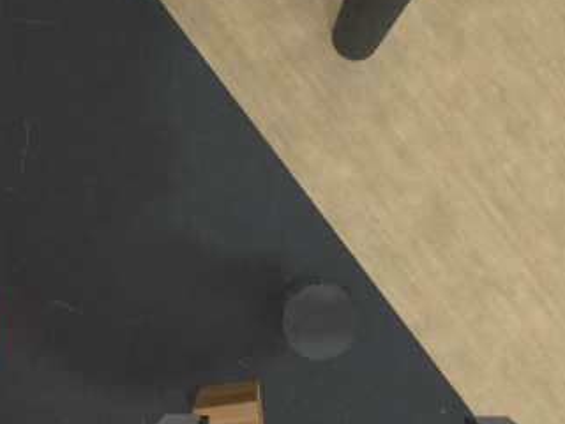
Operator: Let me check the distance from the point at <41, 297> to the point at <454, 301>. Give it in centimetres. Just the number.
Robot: 82.6
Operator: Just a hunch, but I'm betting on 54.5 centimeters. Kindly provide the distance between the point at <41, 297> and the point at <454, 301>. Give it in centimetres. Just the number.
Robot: 82.6
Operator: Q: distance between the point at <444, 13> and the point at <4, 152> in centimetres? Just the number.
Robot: 87.6
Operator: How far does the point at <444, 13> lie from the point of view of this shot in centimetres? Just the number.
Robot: 98.2
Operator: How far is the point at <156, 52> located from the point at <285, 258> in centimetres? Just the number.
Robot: 14.7
